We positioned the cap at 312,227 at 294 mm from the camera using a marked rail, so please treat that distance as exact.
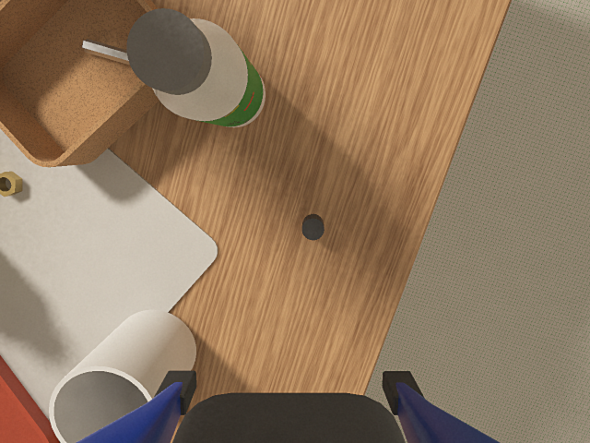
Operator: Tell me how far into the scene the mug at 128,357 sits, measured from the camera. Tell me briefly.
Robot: The depth of the mug at 128,357 is 259 mm.
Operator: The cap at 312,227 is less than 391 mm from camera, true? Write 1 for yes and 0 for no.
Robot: 1
